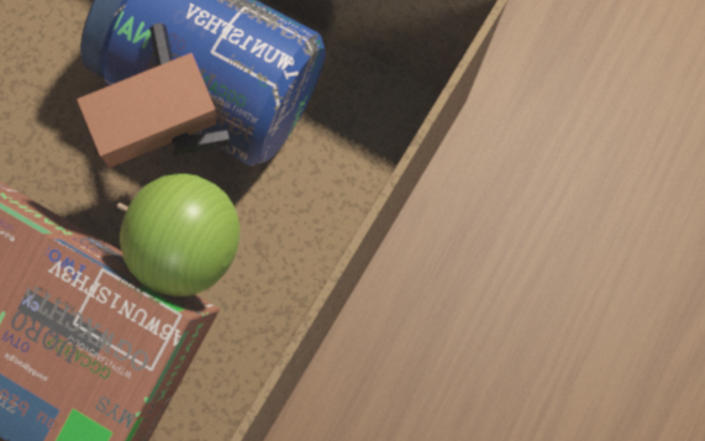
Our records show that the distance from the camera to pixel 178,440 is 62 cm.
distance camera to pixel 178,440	62 cm.
